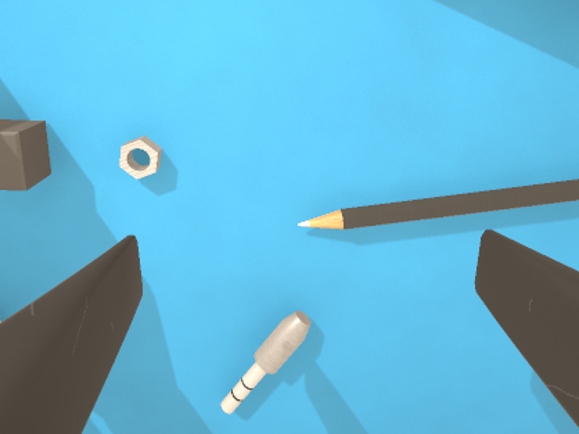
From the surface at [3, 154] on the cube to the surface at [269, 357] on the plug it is 12.3 cm.
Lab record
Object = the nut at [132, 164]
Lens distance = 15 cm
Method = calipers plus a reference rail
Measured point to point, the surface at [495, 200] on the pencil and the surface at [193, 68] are 11.7 cm apart.
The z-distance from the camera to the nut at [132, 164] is 15 cm.
